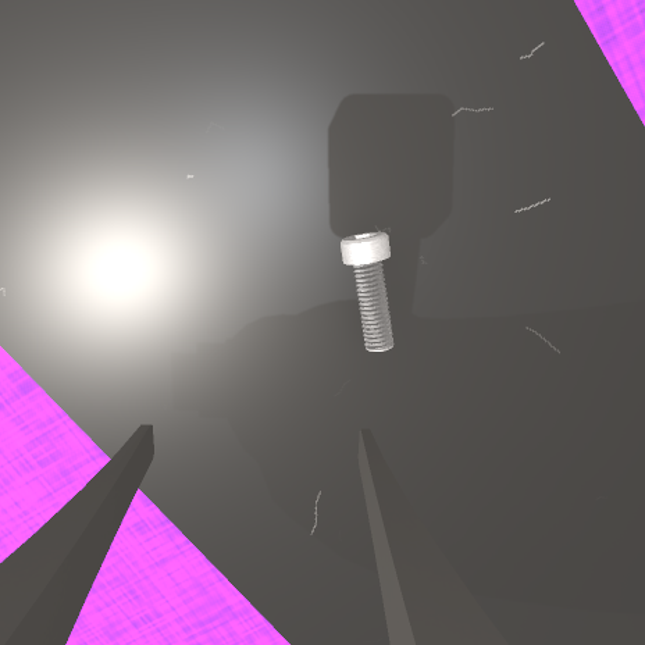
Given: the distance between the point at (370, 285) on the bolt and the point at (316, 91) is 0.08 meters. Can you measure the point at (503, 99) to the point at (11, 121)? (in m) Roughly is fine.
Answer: about 0.2 meters
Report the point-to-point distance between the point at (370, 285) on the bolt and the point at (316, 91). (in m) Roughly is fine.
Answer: 0.08 meters
